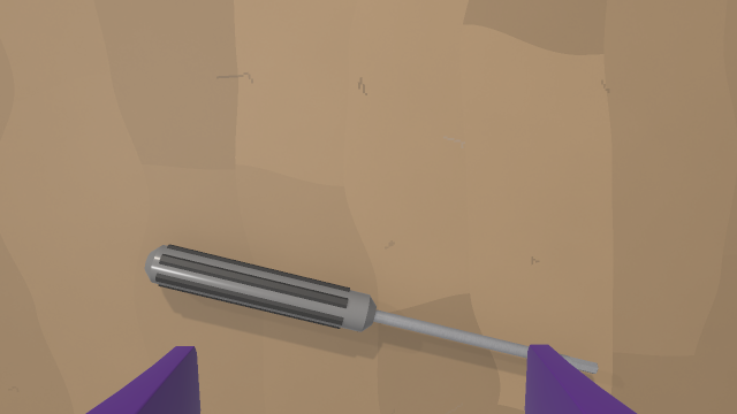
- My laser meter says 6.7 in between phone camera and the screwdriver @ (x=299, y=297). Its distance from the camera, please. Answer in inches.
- 6.7 in.
